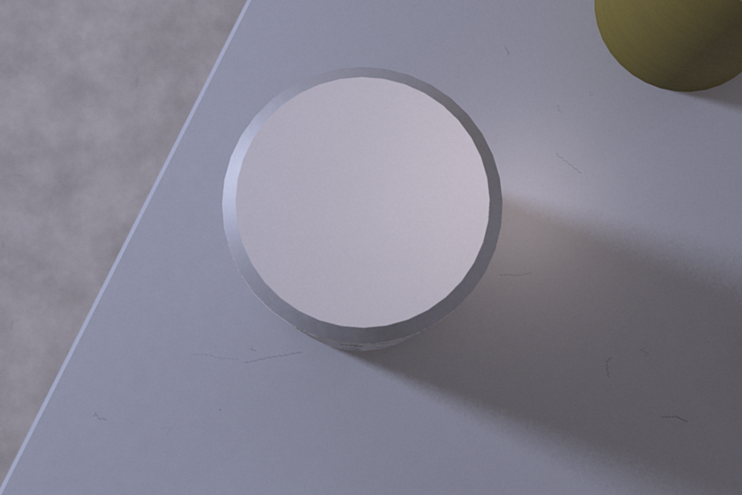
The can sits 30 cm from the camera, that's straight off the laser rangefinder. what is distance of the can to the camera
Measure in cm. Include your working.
Depth = 30.0 cm (as stated)
So the depth is 30.0 cm.
